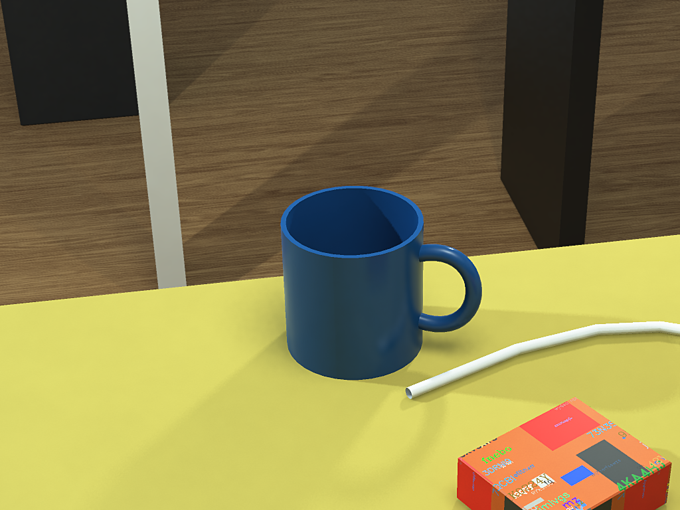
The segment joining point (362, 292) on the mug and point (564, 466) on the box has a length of 0.157 metres.
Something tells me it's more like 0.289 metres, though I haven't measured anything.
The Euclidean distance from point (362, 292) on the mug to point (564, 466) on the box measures 0.157 metres.
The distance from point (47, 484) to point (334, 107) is 2.143 metres.
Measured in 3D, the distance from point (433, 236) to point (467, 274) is 1.6 metres.
